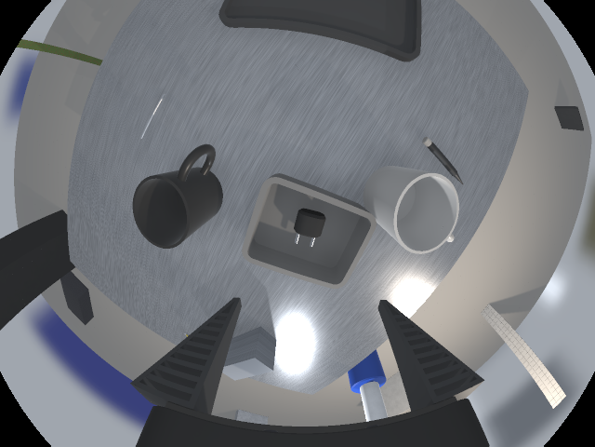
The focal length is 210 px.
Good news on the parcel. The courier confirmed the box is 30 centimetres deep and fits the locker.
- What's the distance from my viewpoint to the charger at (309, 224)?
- Somewhere near 23 centimetres.
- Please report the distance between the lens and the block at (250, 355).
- Close to 26.3 centimetres.
